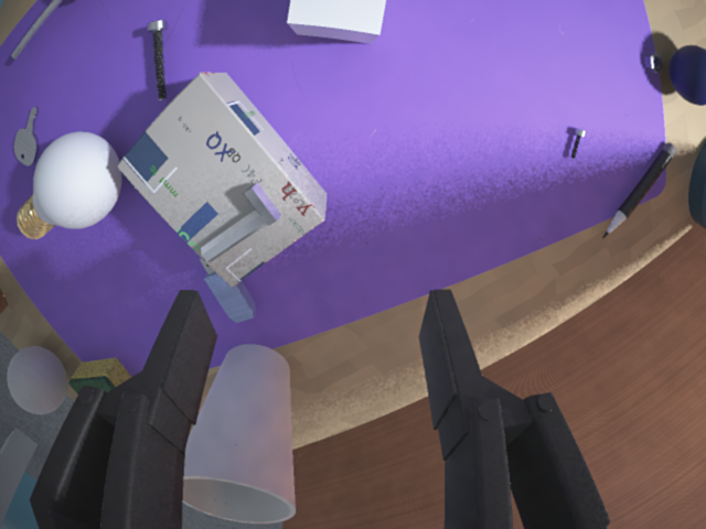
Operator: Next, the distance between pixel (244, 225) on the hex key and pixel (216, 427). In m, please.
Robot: 0.115 metres
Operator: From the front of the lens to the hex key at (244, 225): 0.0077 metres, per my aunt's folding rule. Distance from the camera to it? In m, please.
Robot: That 0.0077 metres doesn't fit this picture. I'd estimate 0.146 metres.
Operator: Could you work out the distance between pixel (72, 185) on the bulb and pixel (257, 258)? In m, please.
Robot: 0.103 metres
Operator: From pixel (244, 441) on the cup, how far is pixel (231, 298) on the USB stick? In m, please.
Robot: 0.088 metres
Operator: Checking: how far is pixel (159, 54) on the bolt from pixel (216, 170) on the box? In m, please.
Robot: 0.078 metres
